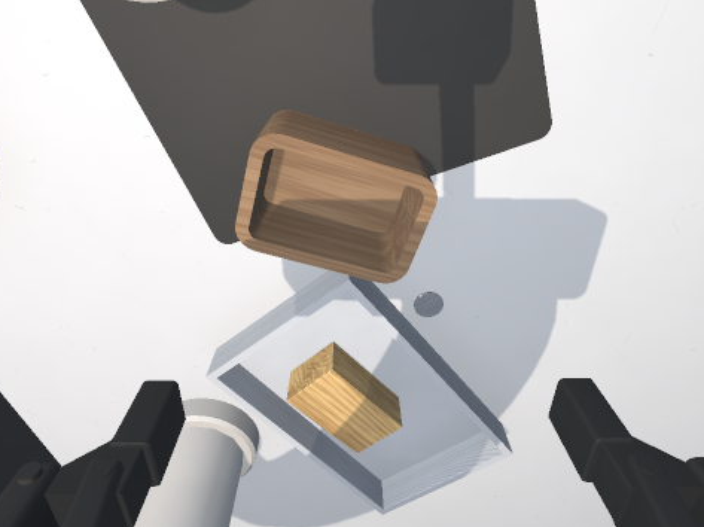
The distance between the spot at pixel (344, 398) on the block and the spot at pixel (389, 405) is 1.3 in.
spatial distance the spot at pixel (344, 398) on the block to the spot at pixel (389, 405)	1.3 in.
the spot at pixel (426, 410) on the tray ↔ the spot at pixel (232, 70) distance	9.2 in.
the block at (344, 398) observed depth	10.4 in.
